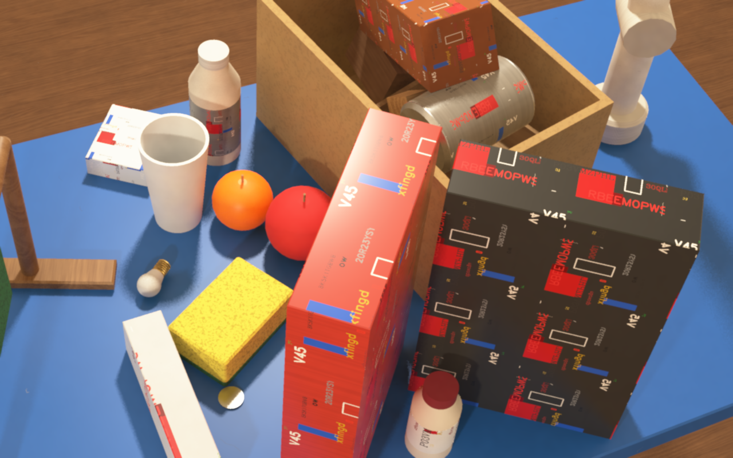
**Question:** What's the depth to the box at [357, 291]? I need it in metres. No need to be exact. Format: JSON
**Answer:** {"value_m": 0.83}

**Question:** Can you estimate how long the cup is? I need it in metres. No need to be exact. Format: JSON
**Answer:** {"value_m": 0.12}

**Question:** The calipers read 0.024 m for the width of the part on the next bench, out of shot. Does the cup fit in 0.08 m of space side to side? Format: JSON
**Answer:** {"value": true}

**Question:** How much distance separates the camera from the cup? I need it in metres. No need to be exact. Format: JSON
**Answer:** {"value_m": 1.15}

